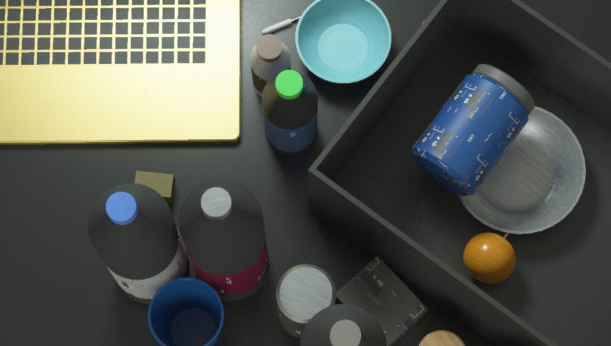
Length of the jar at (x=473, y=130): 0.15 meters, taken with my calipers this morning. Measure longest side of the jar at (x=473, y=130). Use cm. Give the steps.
Real size ≈ 15.0 cm (given)
Answer: 15.0 cm
